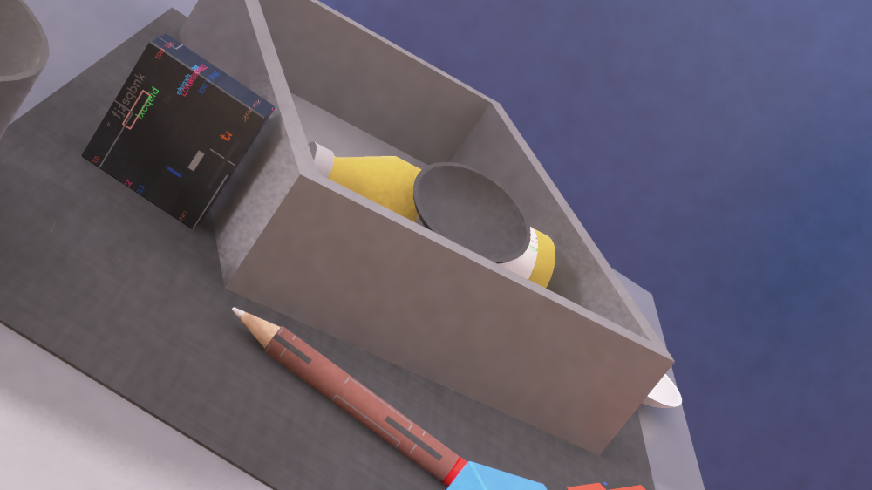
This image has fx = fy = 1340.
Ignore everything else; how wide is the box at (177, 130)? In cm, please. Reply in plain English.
Around 7 centimeters, I'd say.

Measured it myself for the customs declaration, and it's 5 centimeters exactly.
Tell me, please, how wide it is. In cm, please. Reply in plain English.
Based on your figure, 5 centimeters.

